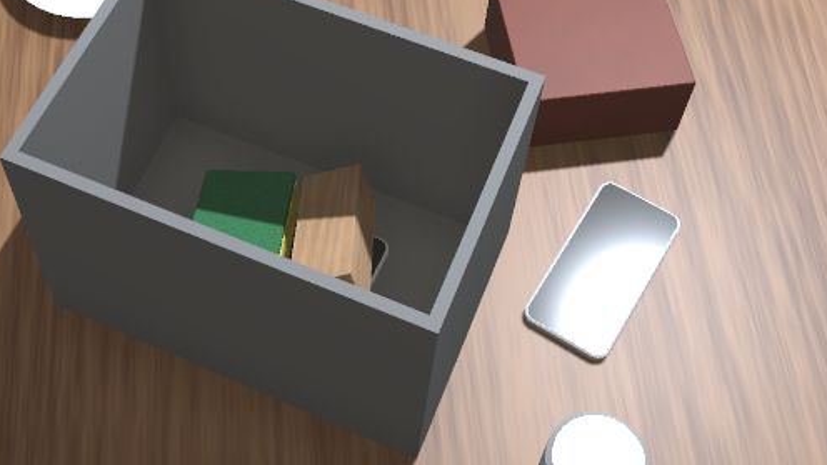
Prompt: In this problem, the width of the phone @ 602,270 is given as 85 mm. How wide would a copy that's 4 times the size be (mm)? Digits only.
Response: 340

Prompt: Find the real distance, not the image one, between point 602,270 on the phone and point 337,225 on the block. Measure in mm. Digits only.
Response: 269

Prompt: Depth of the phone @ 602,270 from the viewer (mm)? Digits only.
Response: 1269

